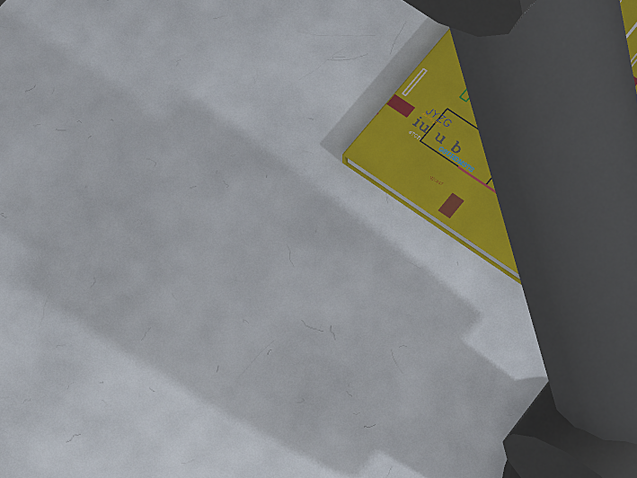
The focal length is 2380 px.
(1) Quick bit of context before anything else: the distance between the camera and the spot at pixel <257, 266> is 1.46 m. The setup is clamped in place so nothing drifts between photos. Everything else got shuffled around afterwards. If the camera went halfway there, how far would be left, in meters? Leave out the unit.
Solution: 0.73
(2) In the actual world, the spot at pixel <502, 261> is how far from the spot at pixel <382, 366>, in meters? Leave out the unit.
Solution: 0.1
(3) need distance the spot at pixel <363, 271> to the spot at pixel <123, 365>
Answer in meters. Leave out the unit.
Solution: 0.16
